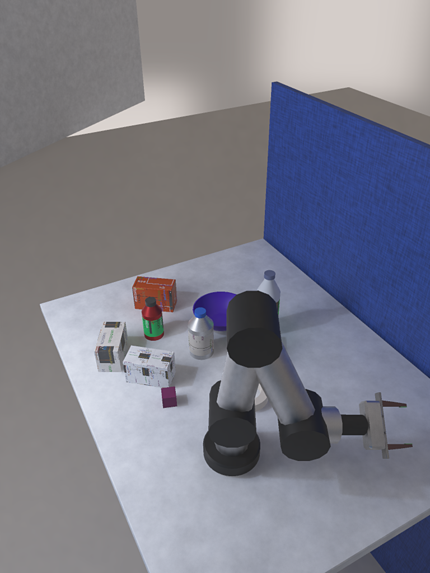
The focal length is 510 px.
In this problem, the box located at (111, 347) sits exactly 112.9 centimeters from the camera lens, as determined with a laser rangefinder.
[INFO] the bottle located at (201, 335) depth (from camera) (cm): 114.1
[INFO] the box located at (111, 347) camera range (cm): 112.9
